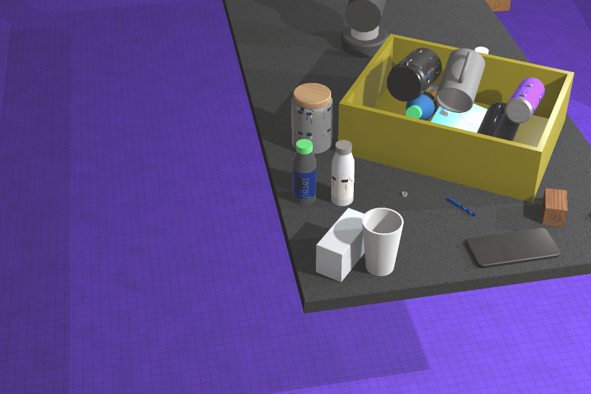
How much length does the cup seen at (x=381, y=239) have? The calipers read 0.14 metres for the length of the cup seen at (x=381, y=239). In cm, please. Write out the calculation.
Actual span: about 14.0 cm (as stated)
There's nothing to calculate: the length is 14.0 cm.
